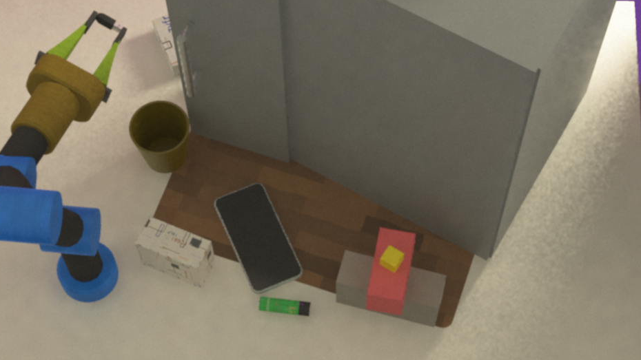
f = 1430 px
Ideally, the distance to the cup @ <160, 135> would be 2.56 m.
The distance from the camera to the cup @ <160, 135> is 1.94 m.
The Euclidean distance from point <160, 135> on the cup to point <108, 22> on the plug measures 0.18 m.
